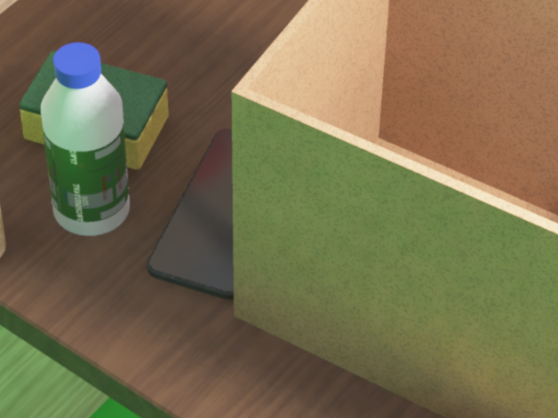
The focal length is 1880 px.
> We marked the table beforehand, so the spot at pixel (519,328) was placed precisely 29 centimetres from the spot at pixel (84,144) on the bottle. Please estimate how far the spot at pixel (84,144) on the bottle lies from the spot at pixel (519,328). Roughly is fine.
It comes to 29 centimetres.
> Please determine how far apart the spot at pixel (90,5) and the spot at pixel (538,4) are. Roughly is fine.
37 centimetres
